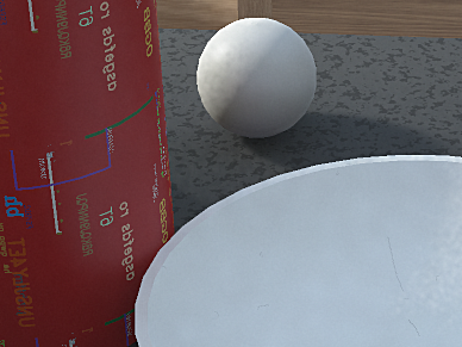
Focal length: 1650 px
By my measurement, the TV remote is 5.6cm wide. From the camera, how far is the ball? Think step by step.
Physical size ≈ 3.7 cm
Edge pixels: (214, 35), (298, 119)
Size in the image = √((298 - 214)² + (119 - 35)²) = 119 px
Depth = focal length × physical size / size in the image = 1650 × 3.7 / 119 = 51.3 cm
